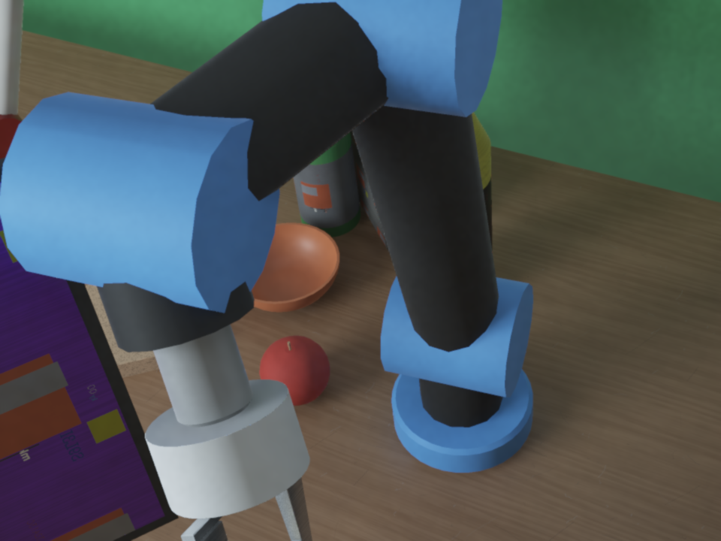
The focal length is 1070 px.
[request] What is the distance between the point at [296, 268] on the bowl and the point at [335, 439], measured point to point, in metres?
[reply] 0.235 m
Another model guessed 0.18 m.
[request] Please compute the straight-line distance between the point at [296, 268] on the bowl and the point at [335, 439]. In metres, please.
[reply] 0.235 m
